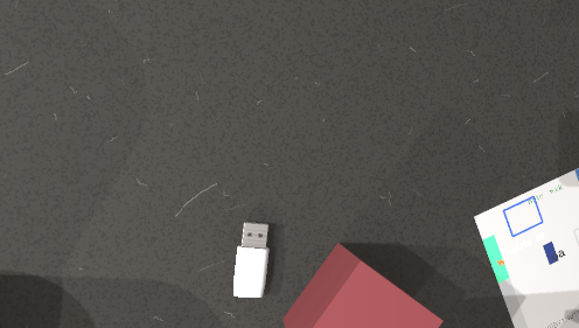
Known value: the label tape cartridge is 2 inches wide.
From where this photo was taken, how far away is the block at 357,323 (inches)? Looks like 8.7 inches.
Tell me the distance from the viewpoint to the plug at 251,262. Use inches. Approximately 10 inches.
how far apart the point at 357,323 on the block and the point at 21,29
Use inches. Around 7.9 inches, point to point.
